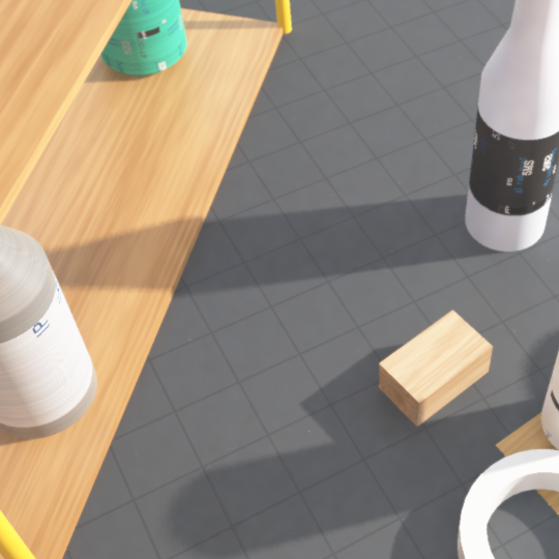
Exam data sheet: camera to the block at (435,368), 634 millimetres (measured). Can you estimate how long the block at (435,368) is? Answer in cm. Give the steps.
Distance ~ 63.4 cm, as given
Edges: (391, 400), (477, 333)
Size in pixels = sqrt((477 - 391)**2 + (400 - 333)**2) = 109 px
Focal length ~ 980 px
Real size = distance * size in pixels / focal length = 63.4 * 109 / 980 = 7.1 cm
